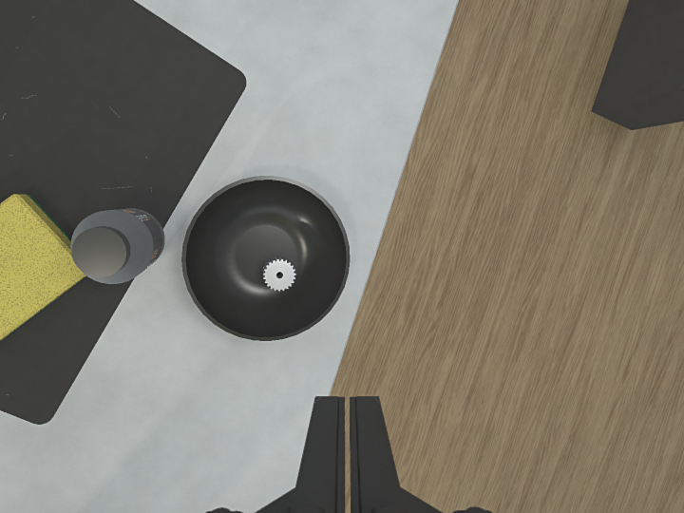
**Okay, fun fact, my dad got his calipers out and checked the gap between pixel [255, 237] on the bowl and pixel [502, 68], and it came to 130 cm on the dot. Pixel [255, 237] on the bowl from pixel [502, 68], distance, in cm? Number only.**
130

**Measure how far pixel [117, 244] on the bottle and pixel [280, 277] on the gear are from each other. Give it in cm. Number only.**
13.5

